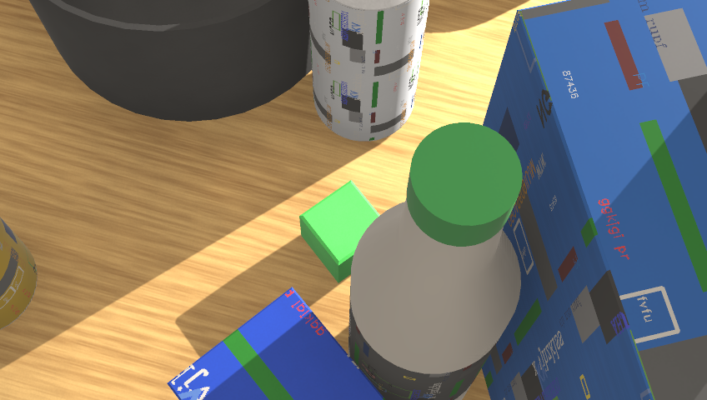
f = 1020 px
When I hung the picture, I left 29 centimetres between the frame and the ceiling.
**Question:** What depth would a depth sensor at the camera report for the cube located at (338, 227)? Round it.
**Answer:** About 48 centimetres.

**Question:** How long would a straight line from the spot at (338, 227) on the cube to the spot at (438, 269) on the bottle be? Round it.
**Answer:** About 18 centimetres.

